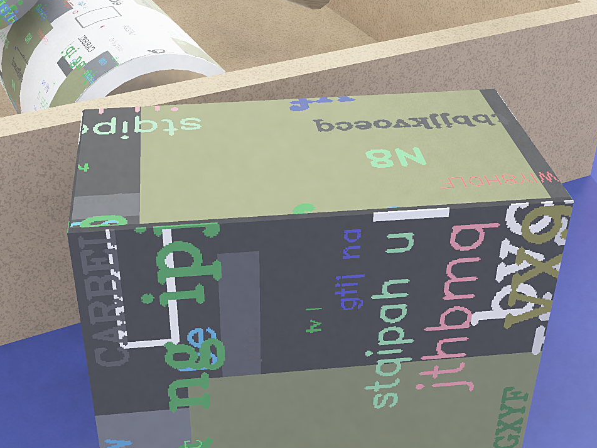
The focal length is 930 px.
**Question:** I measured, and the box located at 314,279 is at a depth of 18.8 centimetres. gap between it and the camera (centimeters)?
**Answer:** 18.8

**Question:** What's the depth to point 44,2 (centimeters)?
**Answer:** 30.9

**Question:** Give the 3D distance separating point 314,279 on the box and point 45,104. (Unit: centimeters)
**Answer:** 12.9

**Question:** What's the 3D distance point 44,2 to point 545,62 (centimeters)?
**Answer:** 16.6

